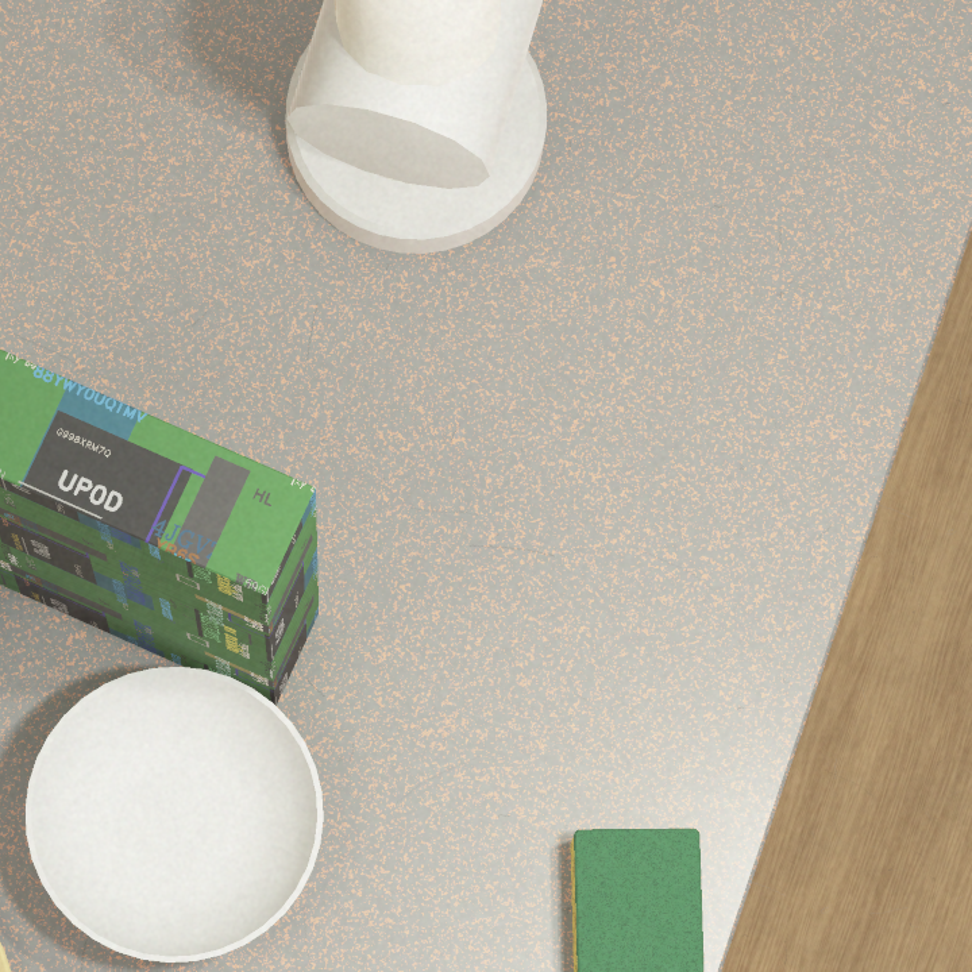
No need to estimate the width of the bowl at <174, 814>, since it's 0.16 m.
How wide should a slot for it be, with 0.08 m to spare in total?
0.24 m.

